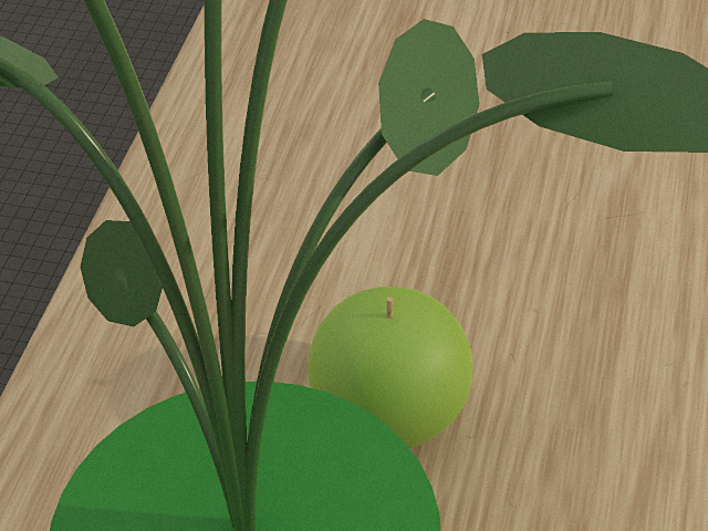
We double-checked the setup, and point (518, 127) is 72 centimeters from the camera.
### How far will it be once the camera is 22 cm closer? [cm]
50 cm

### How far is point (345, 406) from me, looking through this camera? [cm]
46.5 cm

